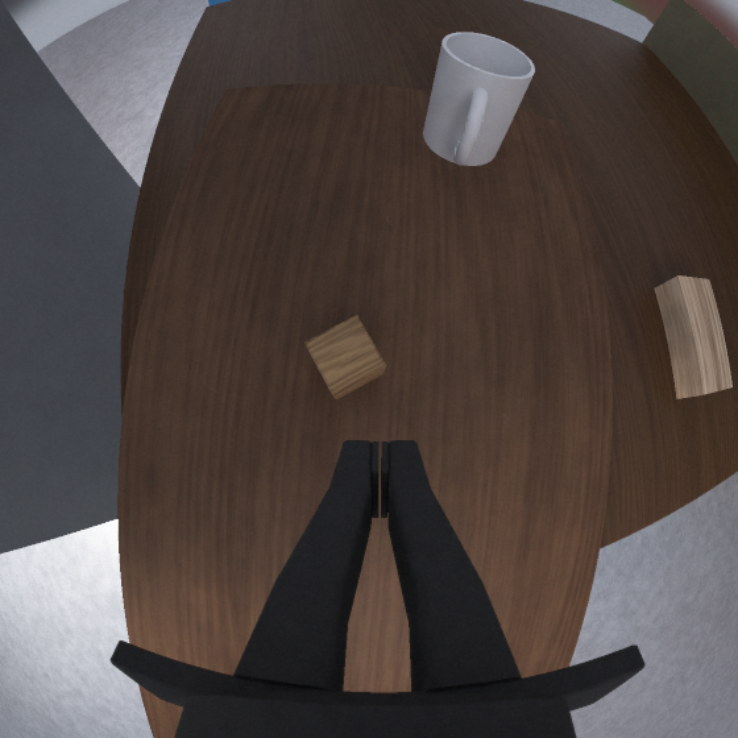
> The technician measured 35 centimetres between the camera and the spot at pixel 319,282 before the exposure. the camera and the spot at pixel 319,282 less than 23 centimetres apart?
No
